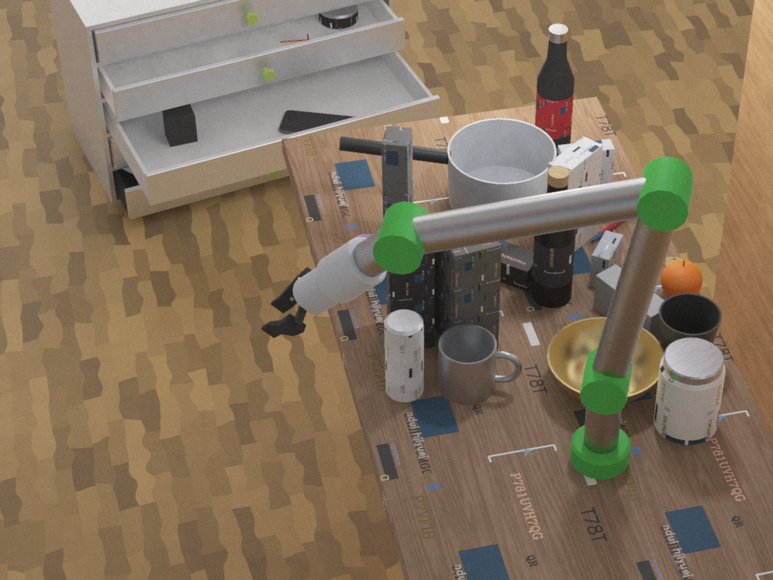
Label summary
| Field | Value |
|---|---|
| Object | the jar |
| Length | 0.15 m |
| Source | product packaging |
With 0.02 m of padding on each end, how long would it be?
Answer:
0.19 m
